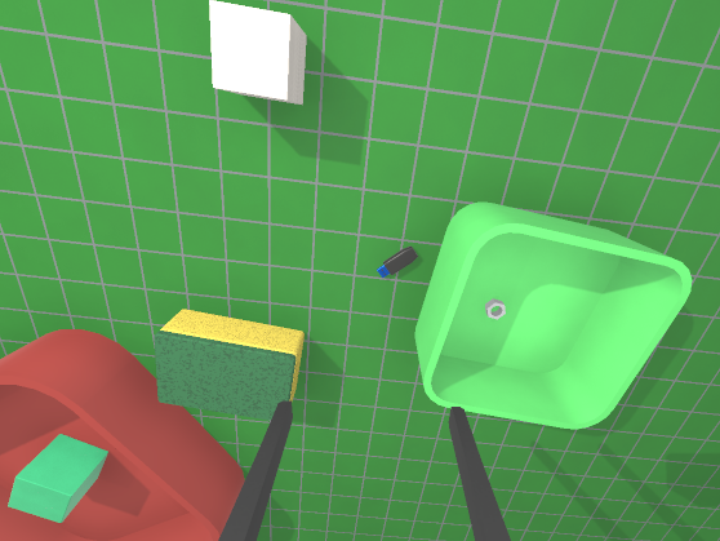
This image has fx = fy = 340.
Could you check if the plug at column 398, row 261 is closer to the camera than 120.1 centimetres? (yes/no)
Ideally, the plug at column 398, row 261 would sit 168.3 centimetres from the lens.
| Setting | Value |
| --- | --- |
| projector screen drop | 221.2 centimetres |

yes

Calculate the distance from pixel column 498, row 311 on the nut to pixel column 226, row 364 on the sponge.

20.3 centimetres

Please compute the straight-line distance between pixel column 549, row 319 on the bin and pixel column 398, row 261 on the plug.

12.8 centimetres

